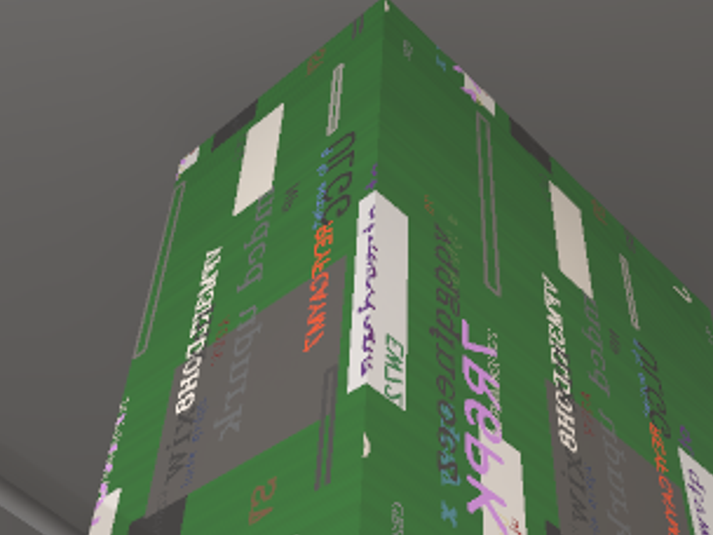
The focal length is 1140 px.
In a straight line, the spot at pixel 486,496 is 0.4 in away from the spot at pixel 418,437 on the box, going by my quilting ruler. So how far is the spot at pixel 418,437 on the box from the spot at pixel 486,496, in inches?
0.4 in, going by the figure you gave.
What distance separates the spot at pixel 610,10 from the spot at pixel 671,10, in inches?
Straight line: 0.3 in.
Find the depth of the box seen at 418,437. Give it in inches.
Depth: 4.3 in.
